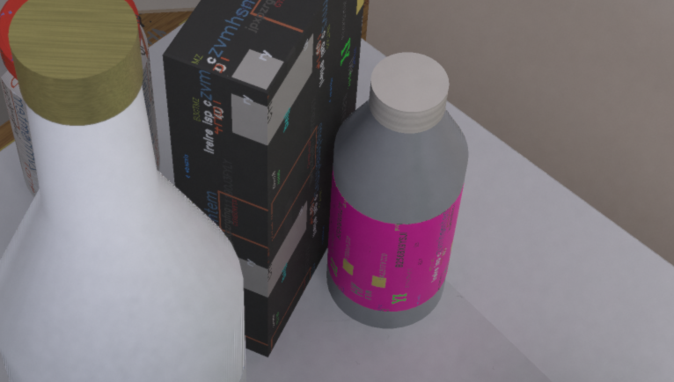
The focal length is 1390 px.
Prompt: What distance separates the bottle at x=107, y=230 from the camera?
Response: 36.3 cm

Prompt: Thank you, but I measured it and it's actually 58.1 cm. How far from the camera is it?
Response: 58.1 cm

